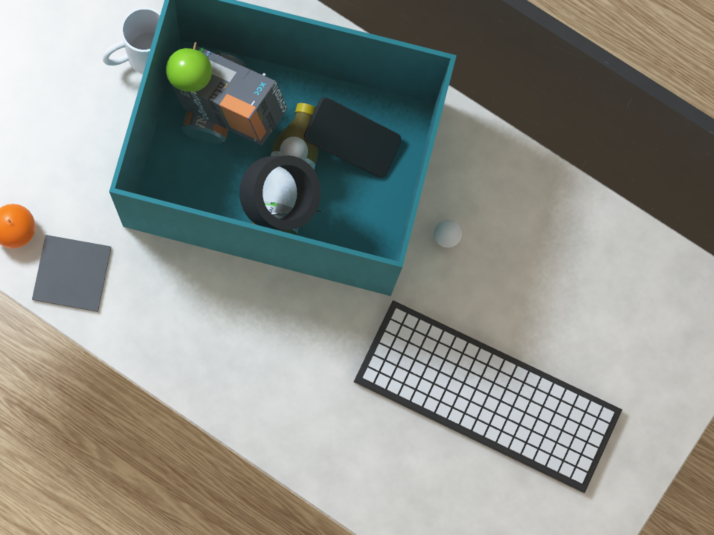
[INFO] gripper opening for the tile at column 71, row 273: 10 centimeters
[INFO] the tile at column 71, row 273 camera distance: 245 centimeters
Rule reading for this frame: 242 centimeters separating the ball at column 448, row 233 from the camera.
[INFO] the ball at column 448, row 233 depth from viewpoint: 242 centimeters
